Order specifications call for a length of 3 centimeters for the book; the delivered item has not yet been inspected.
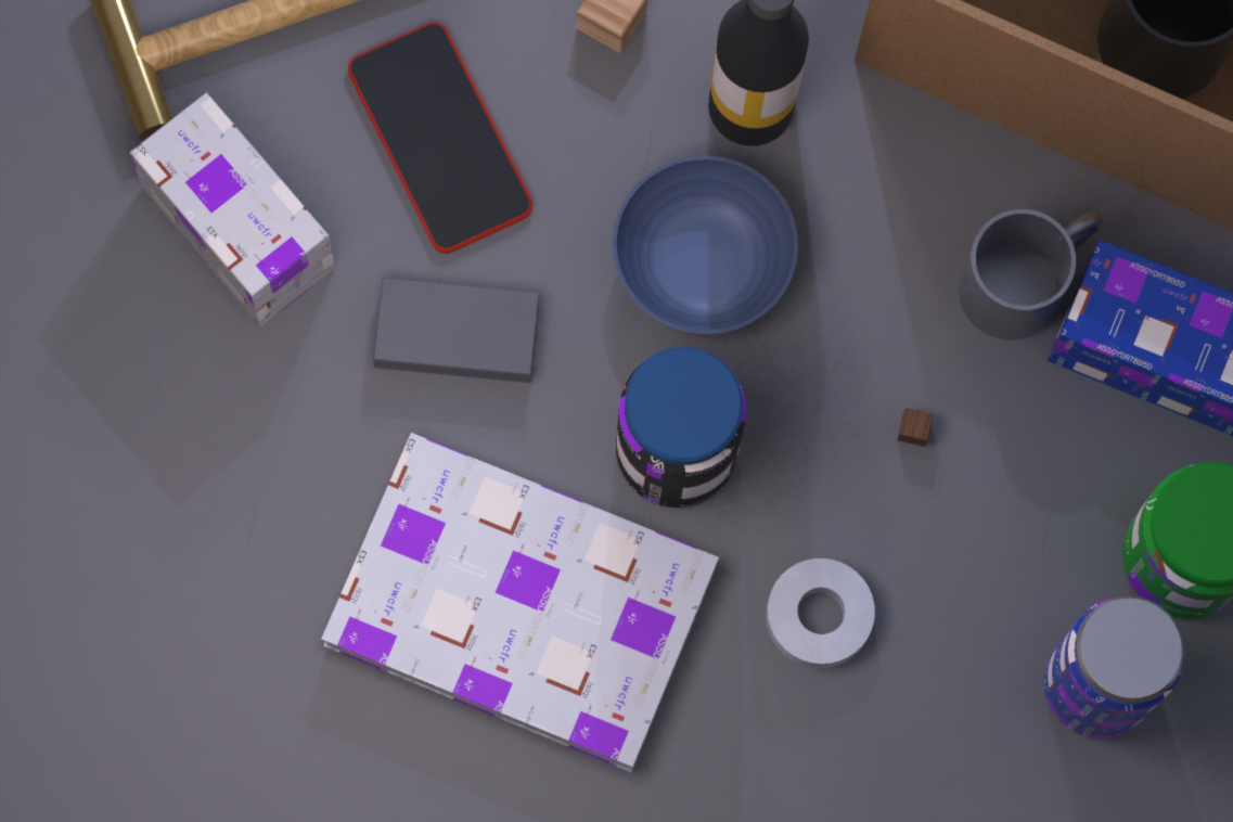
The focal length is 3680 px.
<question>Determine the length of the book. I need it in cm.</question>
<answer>22 centimeters</answer>
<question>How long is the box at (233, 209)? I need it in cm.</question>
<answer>15 centimeters</answer>
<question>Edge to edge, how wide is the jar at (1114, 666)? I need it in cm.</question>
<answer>7 centimeters</answer>
